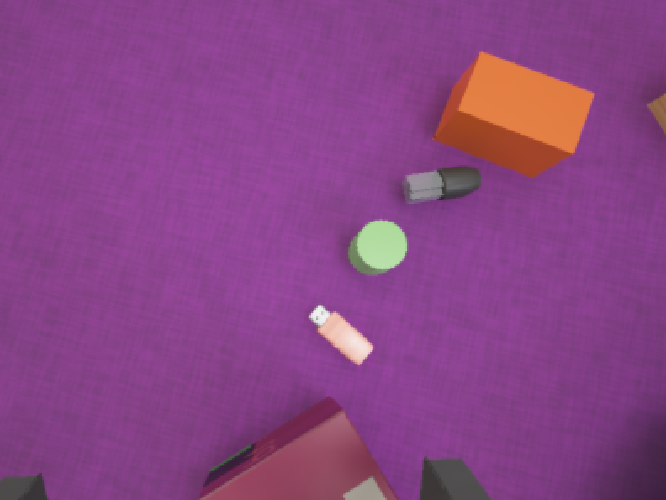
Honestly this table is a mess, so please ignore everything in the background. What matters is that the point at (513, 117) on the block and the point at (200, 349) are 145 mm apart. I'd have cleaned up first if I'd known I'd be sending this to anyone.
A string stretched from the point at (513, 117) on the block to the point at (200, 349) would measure 145 mm.
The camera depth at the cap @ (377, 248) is 153 mm.
